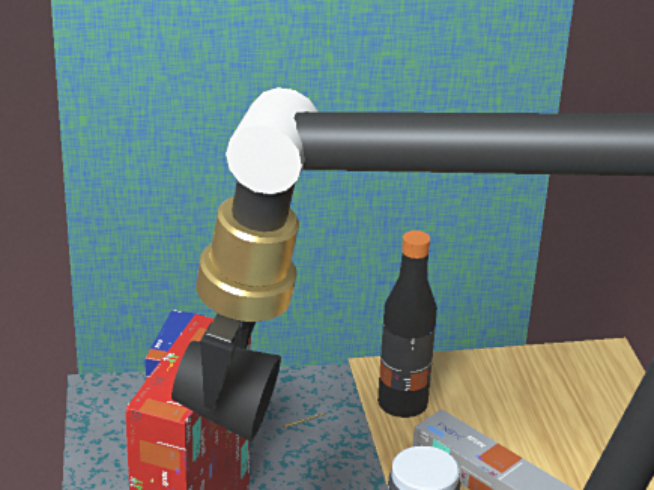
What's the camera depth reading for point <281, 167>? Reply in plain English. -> It's 1099mm away.
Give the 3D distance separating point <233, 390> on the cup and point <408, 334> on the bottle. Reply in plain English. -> 477mm
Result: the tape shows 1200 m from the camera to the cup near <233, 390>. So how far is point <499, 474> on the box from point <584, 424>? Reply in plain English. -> About 184mm, straight-line.
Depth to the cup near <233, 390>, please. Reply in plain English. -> That 1200 m doesn't fit this picture. I'd estimate 1233mm.
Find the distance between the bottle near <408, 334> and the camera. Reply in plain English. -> Maybe 1679mm.
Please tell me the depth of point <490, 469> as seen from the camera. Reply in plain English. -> Roughly 1612mm from the viewpoint.
